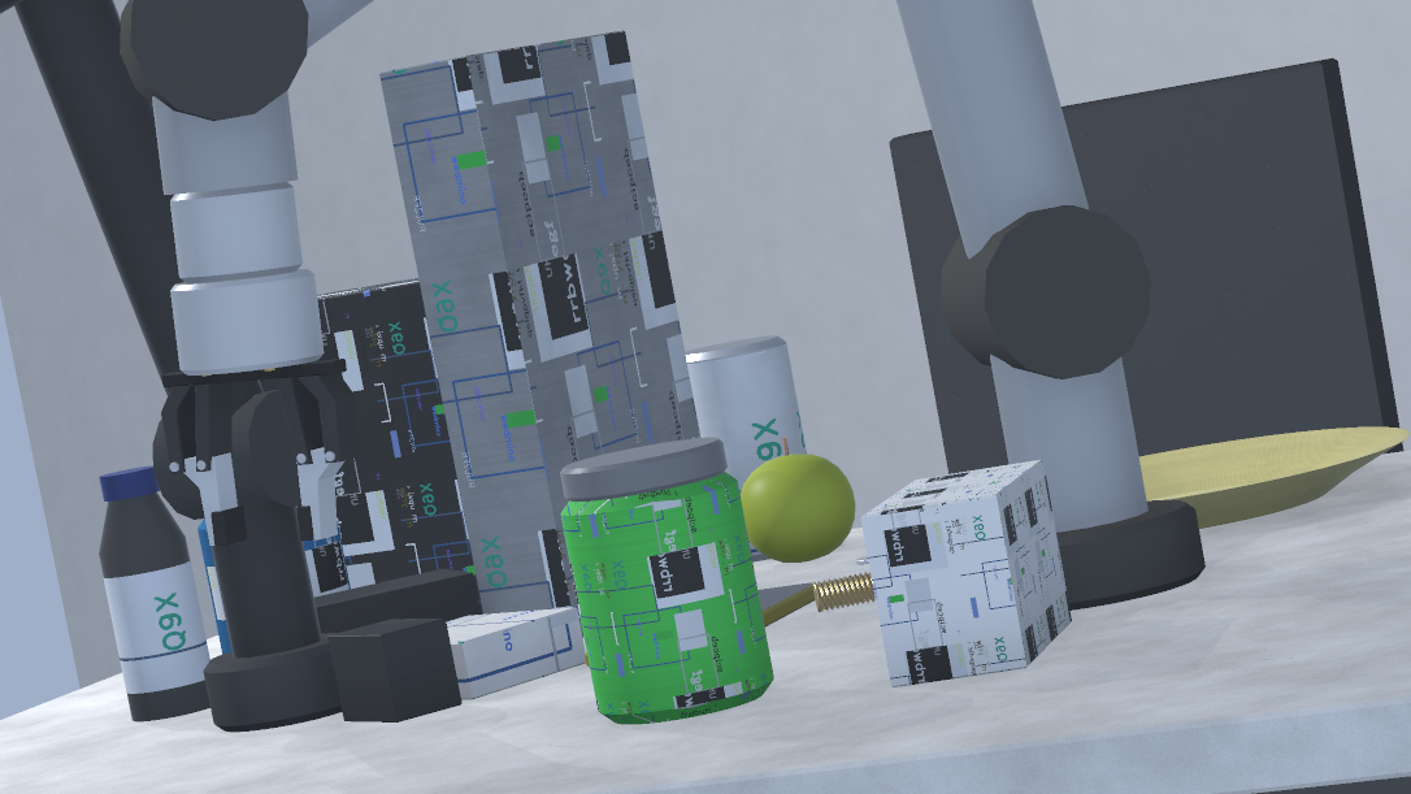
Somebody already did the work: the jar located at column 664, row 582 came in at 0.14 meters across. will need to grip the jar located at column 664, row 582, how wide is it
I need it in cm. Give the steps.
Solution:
Physical size = 14.0 cm (as stated)
There's nothing to calculate: the width is 14.0 cm.
